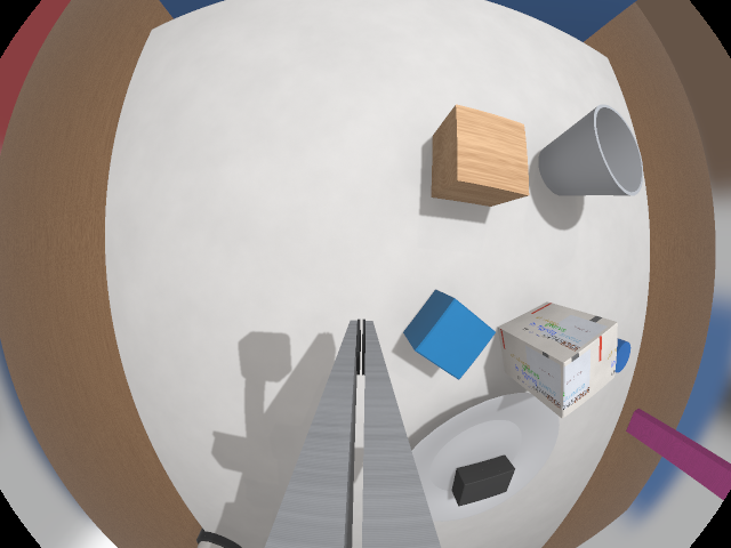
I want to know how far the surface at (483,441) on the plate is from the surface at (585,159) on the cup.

293 millimetres

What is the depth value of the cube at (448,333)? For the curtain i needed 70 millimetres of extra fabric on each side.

174 millimetres

